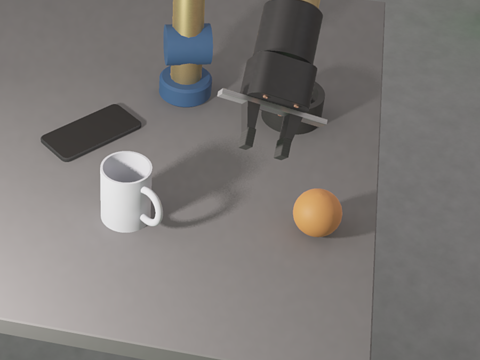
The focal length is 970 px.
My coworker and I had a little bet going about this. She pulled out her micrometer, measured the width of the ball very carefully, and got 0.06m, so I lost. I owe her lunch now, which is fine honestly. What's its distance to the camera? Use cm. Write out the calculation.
Physical size = 6.0 cm (your figure)
Edges: (296, 223), (338, 202)
Apparent size = sqrt((338 - 296)**2 + (223 - 202)**2) = 47 px
Depth = focal length * physical size / apparent size = 970 * 6.0 / 47 = 123.8 cm
